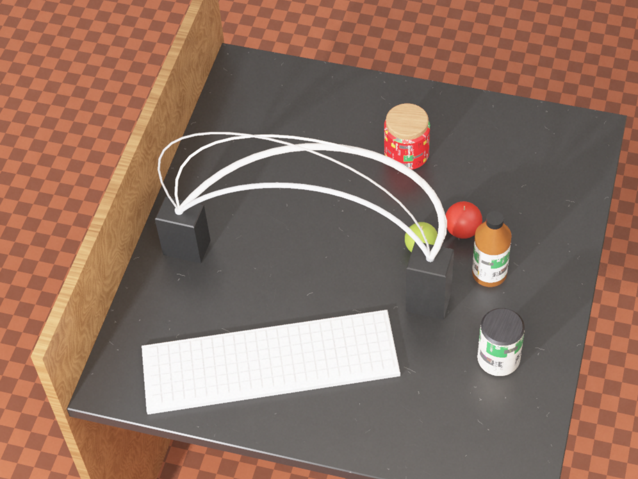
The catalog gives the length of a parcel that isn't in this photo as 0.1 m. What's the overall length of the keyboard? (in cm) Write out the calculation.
Depth ≈ 241.2 cm
Edge pixels: (144, 380), (393, 342)
Apparent span = √((393 - 144)² + (380 - 342)²) = 252 px
Focal length ≈ 1400 px
True span = depth × apparent span / focal length = 241.2 × 252 / 1400 = 43.4 cm
